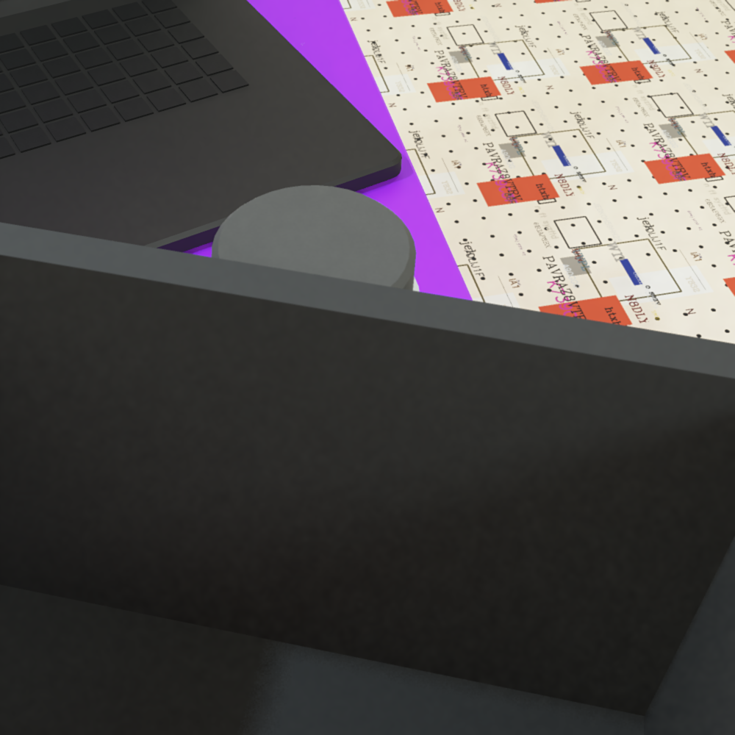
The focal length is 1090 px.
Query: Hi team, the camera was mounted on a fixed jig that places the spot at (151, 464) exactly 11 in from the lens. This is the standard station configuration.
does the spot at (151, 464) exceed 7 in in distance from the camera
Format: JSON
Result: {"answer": true}
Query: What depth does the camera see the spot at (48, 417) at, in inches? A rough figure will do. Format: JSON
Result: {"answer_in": 11}
